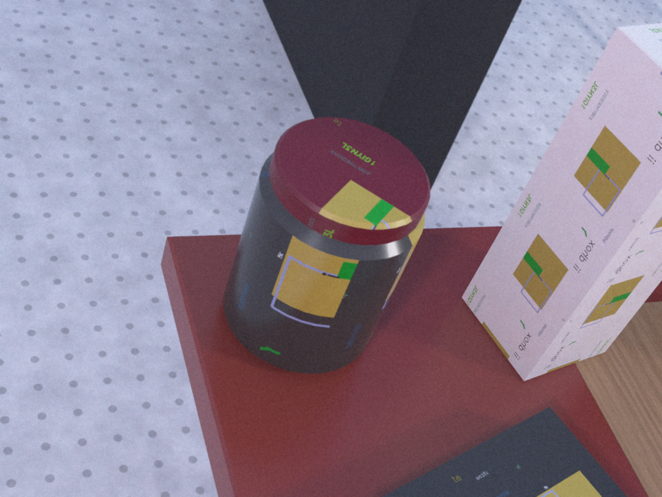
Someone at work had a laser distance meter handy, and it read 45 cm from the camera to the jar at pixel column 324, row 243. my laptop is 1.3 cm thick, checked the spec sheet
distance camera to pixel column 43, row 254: 141 cm
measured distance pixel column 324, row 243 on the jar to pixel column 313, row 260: 1 cm
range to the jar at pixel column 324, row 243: 45 cm
